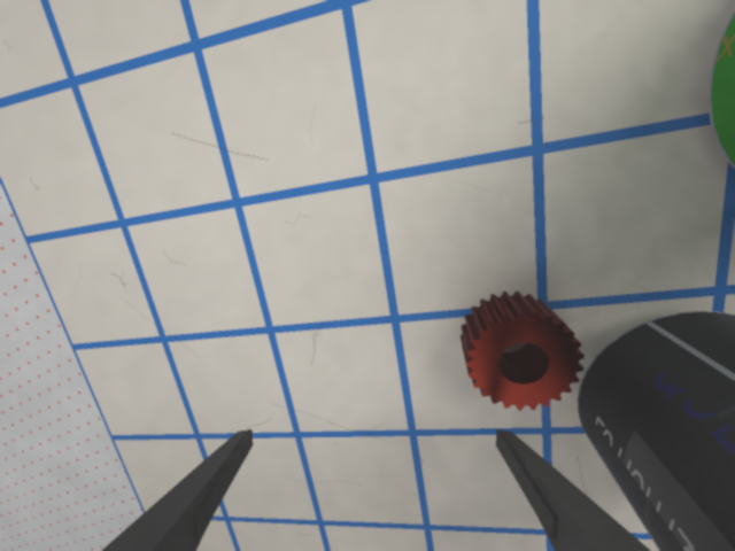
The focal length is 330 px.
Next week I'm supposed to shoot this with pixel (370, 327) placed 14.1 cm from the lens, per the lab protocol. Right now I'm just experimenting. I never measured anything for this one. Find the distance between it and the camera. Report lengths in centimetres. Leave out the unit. 13
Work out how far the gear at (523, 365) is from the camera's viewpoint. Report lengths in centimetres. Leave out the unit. 11.3
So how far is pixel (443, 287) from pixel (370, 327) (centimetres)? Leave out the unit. 3.3
